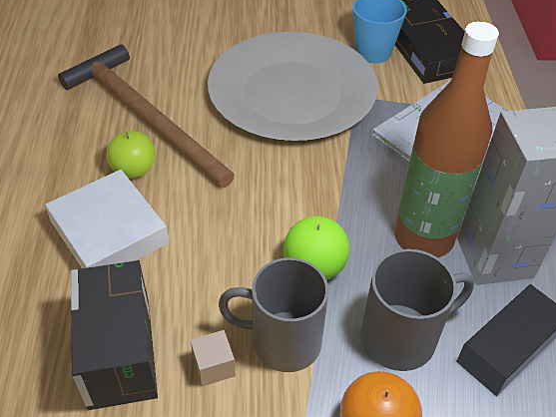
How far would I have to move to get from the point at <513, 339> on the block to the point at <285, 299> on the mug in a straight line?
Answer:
9.6in.
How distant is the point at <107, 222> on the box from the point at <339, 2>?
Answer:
24.1in.
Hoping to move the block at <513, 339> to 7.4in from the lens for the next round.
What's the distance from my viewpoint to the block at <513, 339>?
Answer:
28.8in.
